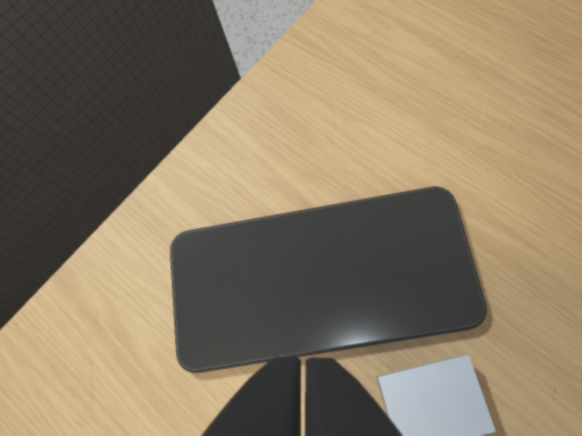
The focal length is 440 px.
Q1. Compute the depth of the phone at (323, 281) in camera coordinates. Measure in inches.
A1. 8.9 in

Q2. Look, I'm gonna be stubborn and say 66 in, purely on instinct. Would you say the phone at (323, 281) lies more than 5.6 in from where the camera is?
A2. yes

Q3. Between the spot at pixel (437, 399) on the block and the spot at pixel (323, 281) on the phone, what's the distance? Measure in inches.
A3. 2.9 in

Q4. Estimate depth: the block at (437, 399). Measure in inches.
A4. 7.7 in

